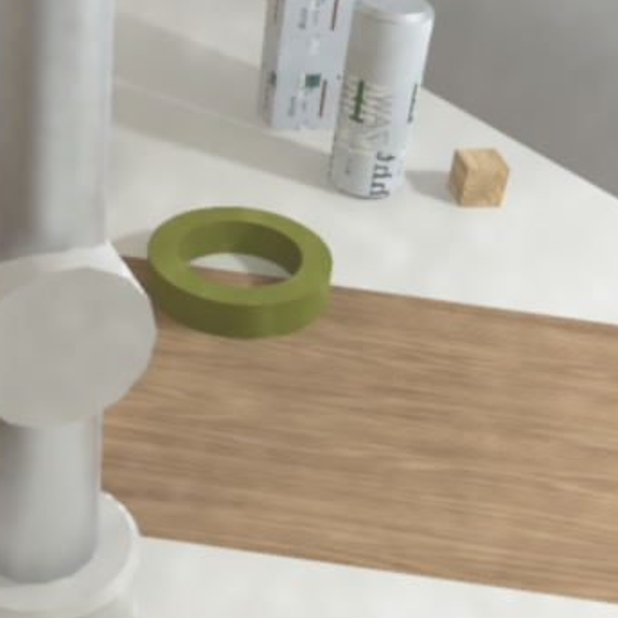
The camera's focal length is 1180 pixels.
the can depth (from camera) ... 78cm
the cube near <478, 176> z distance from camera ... 83cm
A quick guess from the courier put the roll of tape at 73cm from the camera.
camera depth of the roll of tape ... 67cm
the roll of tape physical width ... 11cm
